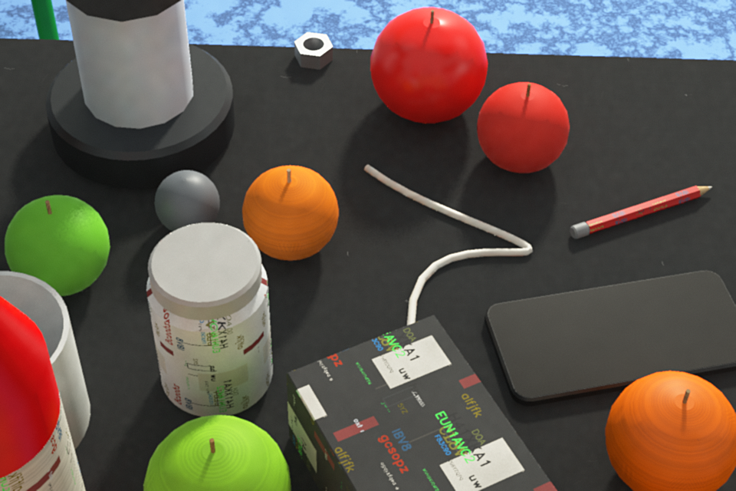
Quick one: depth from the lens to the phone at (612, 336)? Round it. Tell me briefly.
Depth: 81 cm.
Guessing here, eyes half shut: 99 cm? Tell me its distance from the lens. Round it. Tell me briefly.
Roughly 81 cm.
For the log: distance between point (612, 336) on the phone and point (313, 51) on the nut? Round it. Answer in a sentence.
They're about 33 cm apart.
